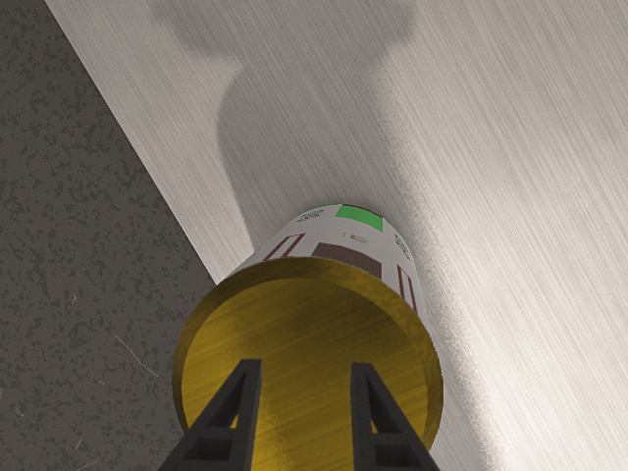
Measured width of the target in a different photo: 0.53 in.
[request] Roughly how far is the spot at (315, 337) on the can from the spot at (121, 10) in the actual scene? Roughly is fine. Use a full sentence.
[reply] The straight-line distance between the spot at (315, 337) on the can and the spot at (121, 10) is 7 in.
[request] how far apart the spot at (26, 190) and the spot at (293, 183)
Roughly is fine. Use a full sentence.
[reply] Between the spot at (26, 190) and the spot at (293, 183), the distance is 5 in.
